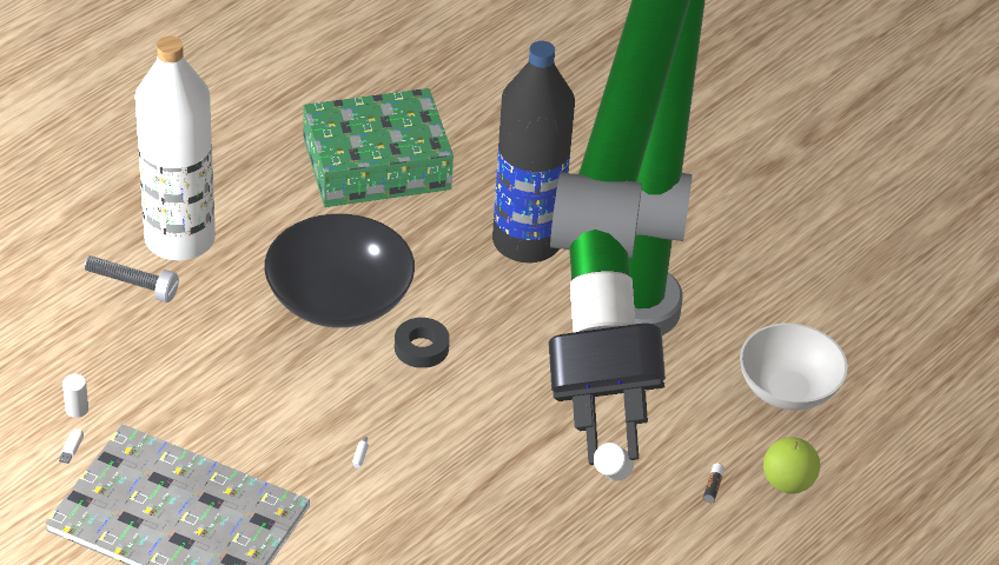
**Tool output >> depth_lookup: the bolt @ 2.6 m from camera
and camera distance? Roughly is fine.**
That's given as 2.6 m.

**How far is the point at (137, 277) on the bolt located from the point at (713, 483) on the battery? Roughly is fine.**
It comes to 0.6 m.

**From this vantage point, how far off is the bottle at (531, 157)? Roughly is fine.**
It's 2.6 m away.

